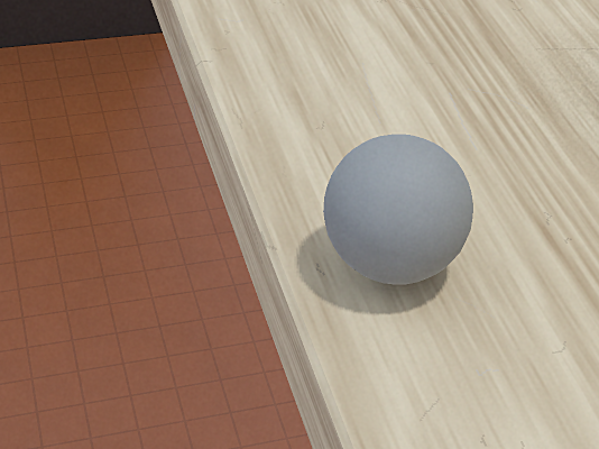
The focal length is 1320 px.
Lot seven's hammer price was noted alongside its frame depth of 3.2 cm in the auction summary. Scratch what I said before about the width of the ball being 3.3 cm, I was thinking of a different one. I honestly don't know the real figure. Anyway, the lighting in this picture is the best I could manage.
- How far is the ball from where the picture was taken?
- 35.7 cm
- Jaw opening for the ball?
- 4.1 cm
